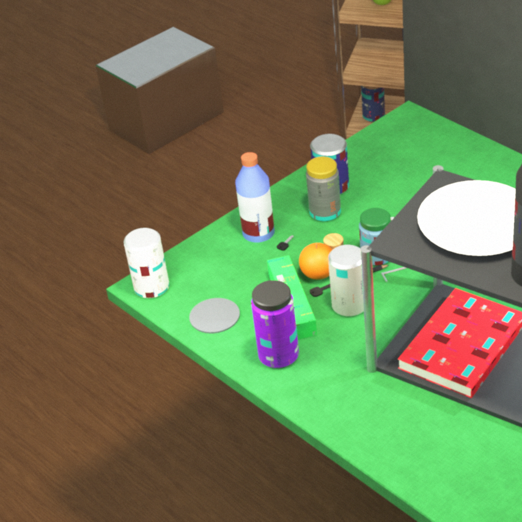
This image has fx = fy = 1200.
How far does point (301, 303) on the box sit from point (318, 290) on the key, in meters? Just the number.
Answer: 0.08
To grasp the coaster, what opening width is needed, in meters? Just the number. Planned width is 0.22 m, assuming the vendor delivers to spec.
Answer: 0.09
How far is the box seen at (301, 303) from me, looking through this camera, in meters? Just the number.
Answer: 2.16
